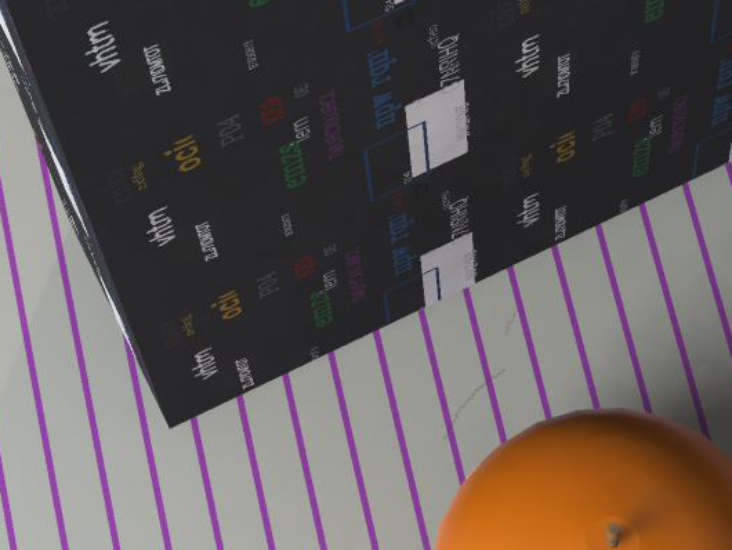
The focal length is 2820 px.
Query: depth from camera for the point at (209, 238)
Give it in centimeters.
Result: Roughly 56.1 centimeters from the viewpoint.
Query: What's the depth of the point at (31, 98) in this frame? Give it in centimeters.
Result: Approximately 53.5 centimeters.
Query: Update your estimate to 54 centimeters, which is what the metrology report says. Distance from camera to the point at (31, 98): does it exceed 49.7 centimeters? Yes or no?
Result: yes
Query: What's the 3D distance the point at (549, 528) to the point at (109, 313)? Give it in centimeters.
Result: Straight line: 14.2 centimeters.
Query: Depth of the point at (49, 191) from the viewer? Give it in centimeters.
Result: Depth: 67.5 centimeters.
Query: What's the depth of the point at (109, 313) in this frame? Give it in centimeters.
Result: 66.3 centimeters from the camera.
